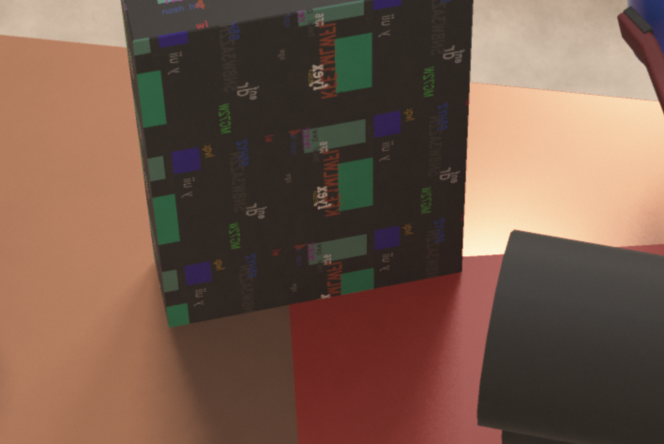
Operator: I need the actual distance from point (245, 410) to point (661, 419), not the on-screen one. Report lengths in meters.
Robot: 0.5
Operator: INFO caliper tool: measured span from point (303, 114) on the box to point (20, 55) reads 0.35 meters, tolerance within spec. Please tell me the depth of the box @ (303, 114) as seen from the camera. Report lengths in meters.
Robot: 1.58
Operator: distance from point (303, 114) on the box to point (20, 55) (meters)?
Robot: 0.35
